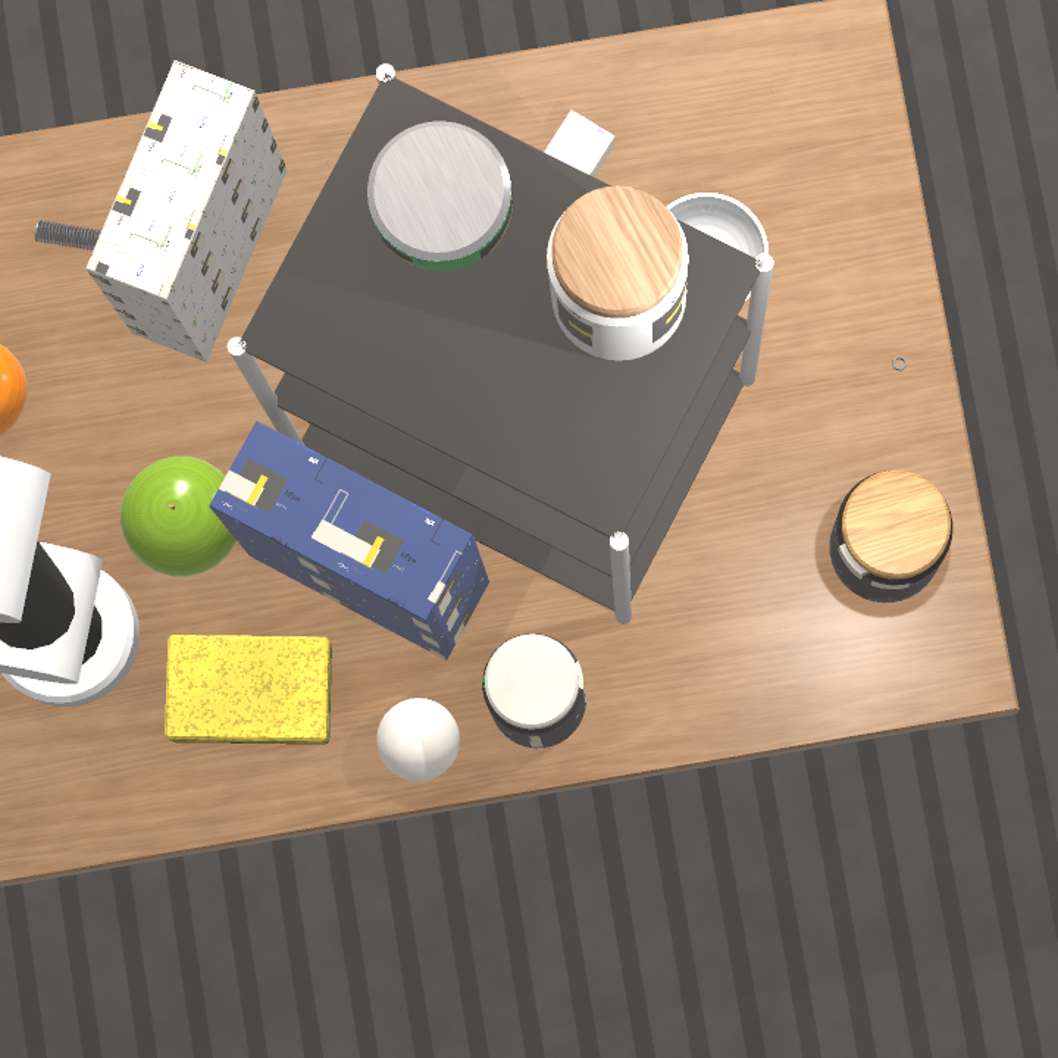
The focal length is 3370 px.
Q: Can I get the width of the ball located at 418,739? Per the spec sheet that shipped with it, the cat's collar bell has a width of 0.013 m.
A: 0.06 m
